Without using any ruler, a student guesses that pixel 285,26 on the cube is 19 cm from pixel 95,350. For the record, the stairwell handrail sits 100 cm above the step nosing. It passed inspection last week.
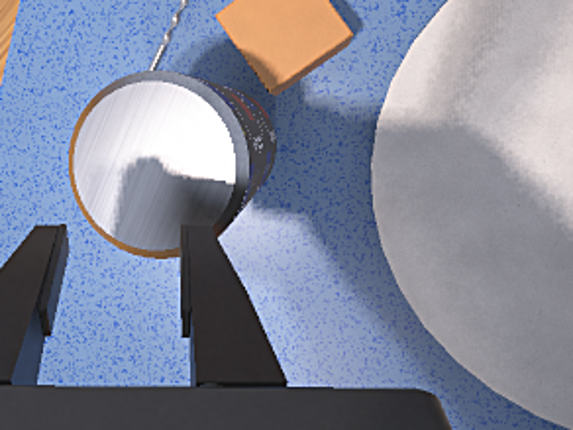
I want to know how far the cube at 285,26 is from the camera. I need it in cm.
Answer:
24.4 cm
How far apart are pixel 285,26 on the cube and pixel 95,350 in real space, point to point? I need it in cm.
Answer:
21.9 cm
